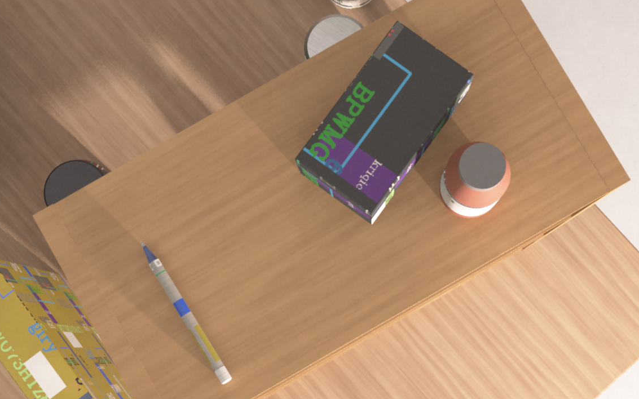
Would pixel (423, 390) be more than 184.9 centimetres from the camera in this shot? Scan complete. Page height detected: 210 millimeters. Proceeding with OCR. No.
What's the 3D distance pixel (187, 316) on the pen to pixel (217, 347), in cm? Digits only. 3.2
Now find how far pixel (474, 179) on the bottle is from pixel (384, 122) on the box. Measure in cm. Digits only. 8.7
